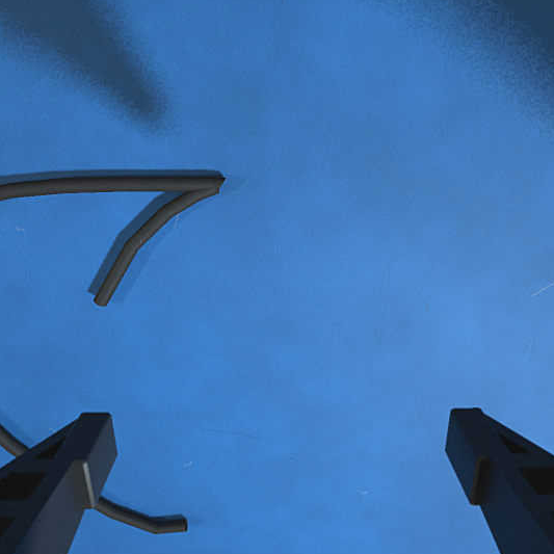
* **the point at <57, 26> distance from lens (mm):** 158
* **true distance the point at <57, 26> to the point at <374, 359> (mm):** 173
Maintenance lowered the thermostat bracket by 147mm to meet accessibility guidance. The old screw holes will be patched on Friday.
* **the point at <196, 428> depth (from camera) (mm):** 219
